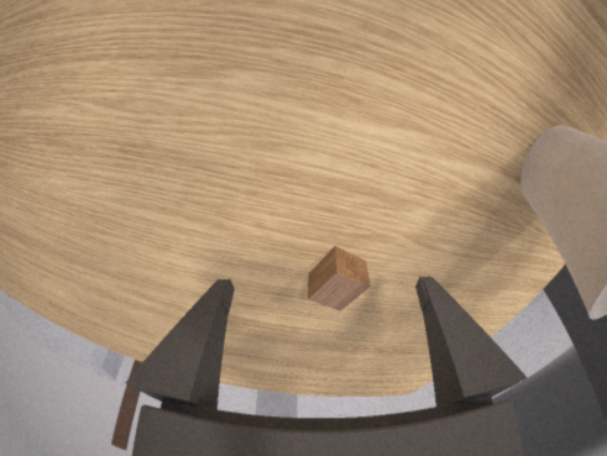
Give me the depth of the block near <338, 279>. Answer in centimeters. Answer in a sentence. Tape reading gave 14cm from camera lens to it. The depth of the block near <338, 279> is 14 centimeters.
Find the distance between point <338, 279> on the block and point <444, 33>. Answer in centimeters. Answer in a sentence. Point <338, 279> on the block and point <444, 33> are 13.1 centimeters apart.
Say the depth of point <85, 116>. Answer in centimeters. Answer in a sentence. The z-distance from the camera to point <85, 116> is 10.4 centimeters.
